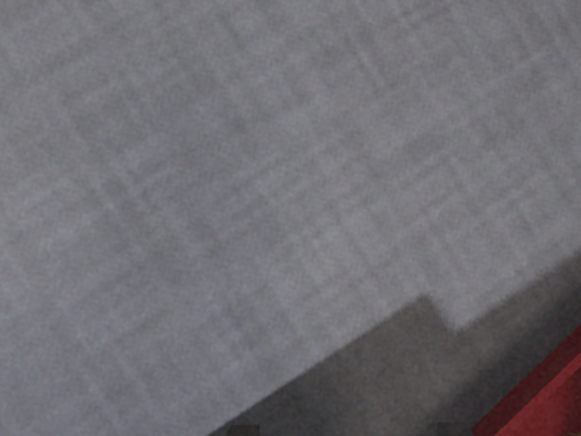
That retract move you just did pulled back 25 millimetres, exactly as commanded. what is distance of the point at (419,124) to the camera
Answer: Approx. 192 millimetres.
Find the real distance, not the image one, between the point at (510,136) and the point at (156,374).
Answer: Approx. 144 millimetres.
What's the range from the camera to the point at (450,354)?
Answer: Approx. 195 millimetres.
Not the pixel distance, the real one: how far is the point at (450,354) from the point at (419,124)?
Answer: Approx. 81 millimetres.
